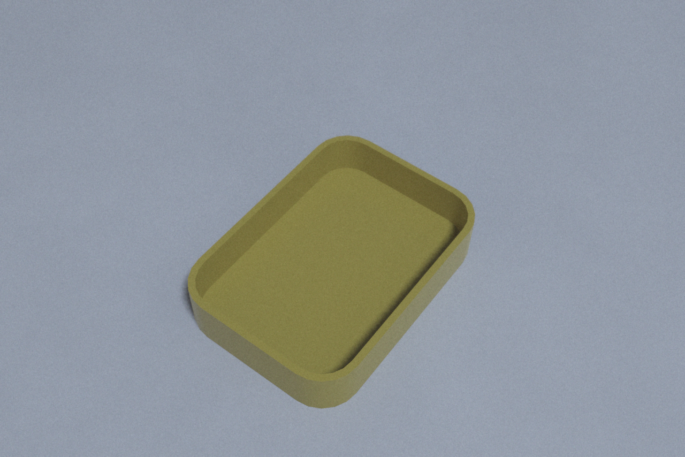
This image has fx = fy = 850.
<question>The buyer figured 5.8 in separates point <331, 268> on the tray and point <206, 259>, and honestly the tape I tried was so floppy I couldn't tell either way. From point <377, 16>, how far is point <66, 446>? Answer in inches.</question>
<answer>8.9</answer>
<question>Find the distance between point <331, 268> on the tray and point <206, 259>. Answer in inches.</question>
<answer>1.7</answer>
